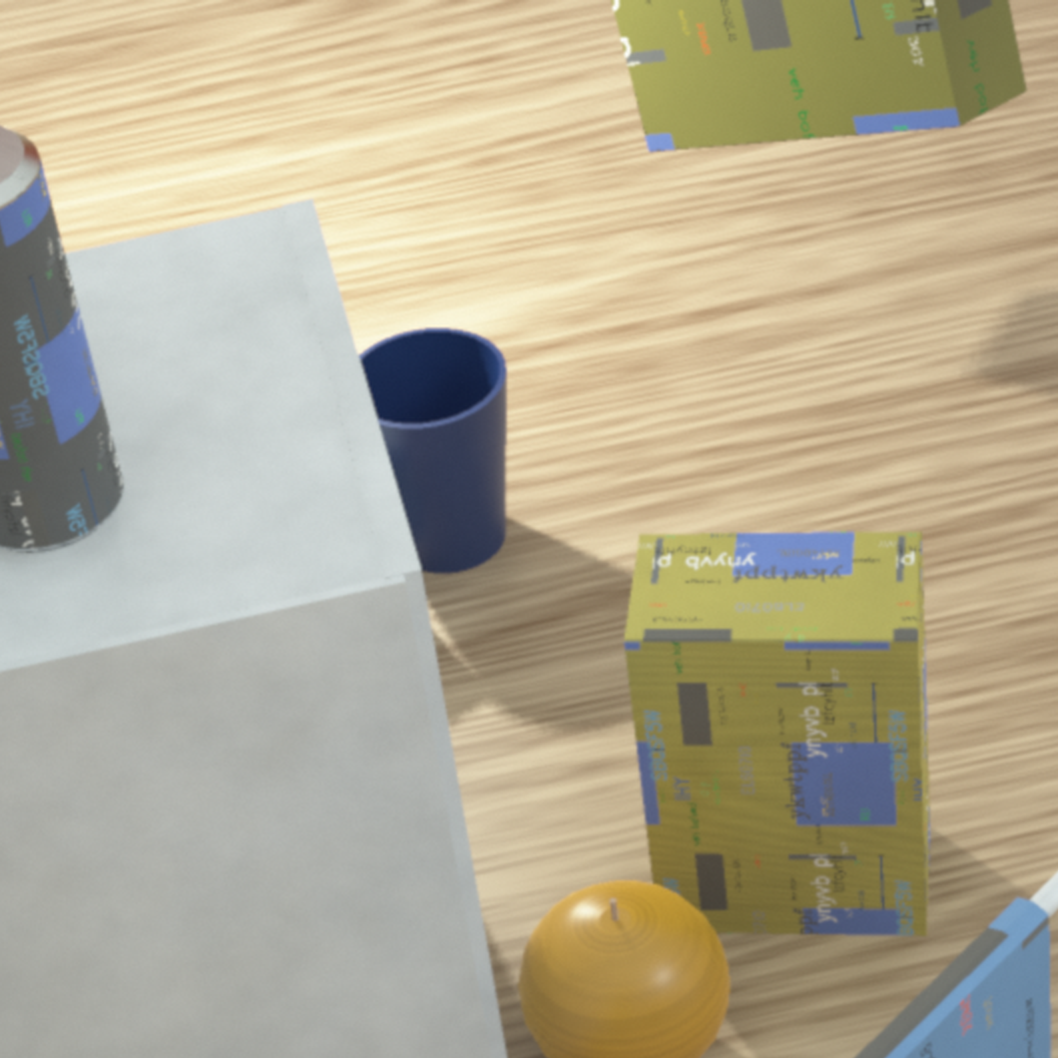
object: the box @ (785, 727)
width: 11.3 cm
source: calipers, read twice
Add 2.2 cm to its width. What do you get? 13.5 cm
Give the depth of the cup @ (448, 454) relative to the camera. Around 139 cm
